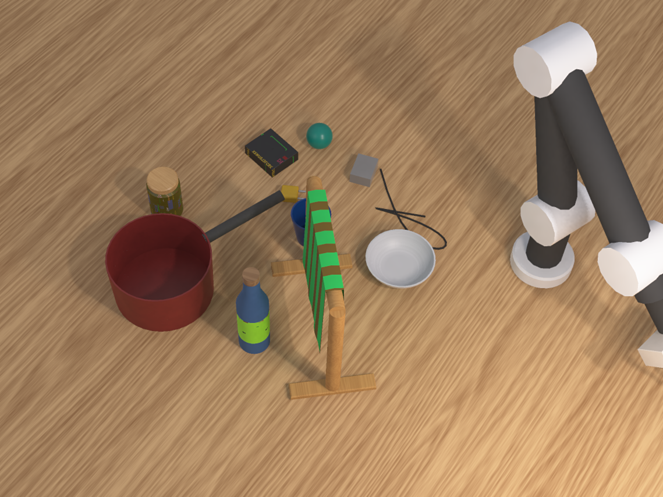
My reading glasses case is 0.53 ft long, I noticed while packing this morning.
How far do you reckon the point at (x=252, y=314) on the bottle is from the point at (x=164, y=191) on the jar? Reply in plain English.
Looks like 1.2 ft.
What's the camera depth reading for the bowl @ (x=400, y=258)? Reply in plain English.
The camera is 7.4 ft from the bowl @ (x=400, y=258).
